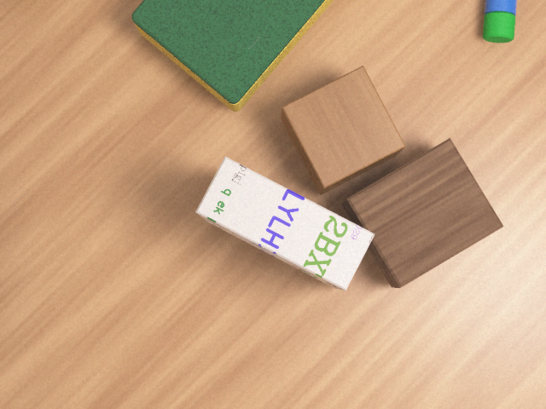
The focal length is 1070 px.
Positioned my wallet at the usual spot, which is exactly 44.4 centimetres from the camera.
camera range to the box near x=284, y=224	47.1 centimetres
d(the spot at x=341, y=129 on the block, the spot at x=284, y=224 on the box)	6.9 centimetres
